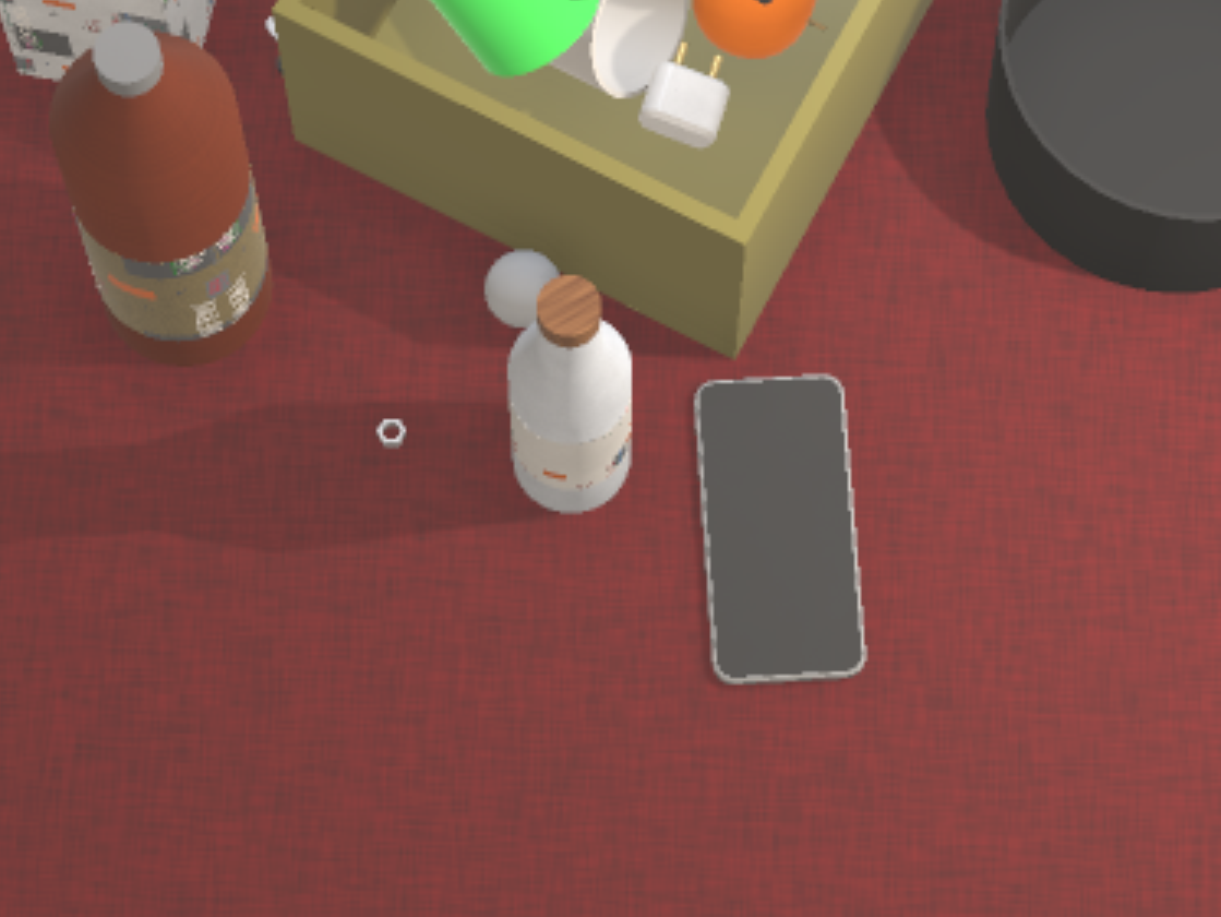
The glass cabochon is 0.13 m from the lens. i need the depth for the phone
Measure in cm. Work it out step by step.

Actual size ≈ 7.5 cm
Edge pixels: (706, 534), (853, 524)
Size in pixels = √((853 - 706)² + (534 - 524)²) = 147 px
Focal length ≈ 4310 px
Distance = focal length × actual size / size in pixels = 4310 × 7.5 / 147 = 219.9 cm
